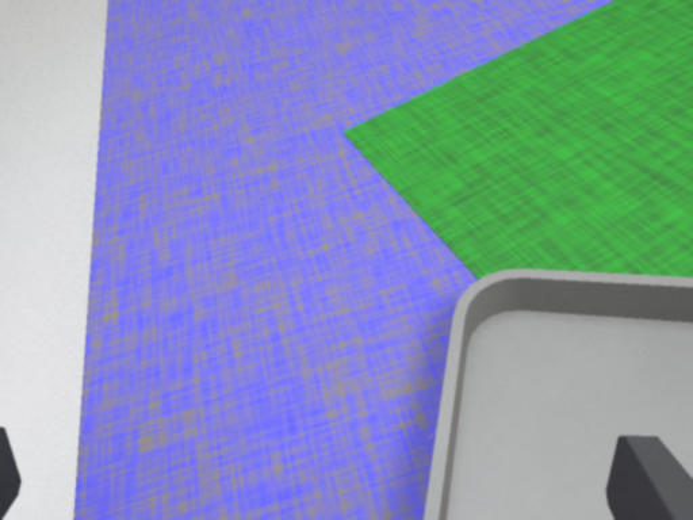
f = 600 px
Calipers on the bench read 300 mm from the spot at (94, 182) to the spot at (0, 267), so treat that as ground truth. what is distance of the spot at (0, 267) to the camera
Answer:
approx. 1379 mm
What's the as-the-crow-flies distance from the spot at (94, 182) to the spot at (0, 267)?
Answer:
300 mm
